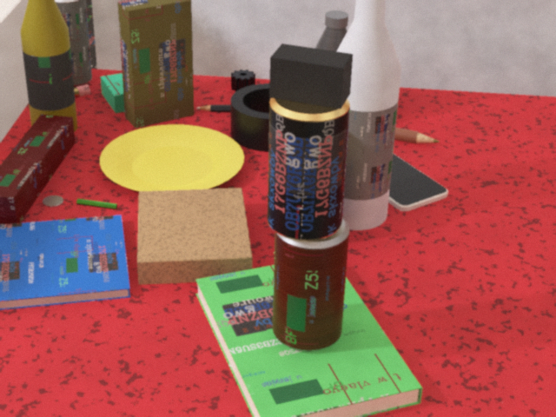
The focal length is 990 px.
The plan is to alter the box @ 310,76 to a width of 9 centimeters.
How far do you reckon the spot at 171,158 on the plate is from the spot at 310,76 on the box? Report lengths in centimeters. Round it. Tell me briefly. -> Somewhere around 49 centimeters.
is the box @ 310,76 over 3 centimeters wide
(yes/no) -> yes
